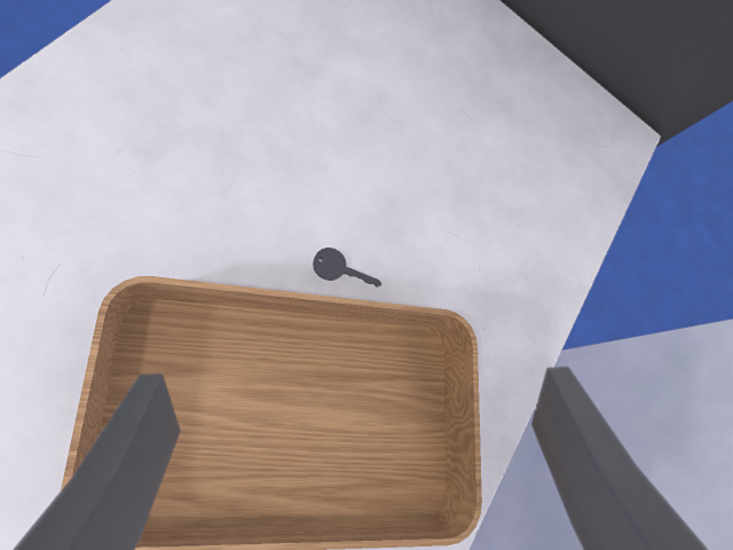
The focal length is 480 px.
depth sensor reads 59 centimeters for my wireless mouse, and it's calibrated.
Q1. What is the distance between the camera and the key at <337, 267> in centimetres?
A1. about 39.9 centimeters

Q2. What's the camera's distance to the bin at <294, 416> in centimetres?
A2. about 35.8 centimeters

